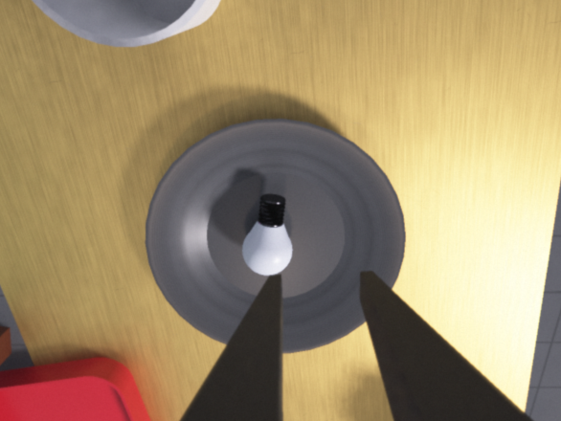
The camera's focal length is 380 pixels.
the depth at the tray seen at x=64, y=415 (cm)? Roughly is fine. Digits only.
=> 34
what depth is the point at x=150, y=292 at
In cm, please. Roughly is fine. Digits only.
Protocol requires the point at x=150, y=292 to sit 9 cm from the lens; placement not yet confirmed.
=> 29
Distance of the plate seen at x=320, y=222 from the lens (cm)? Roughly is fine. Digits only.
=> 27
